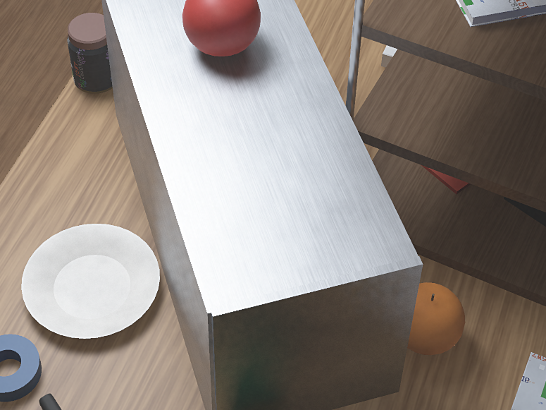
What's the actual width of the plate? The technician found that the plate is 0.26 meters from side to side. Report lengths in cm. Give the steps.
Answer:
Actual span ~ 26.0 cm (from the question)
There's nothing to calculate: the width is 26.0 cm.
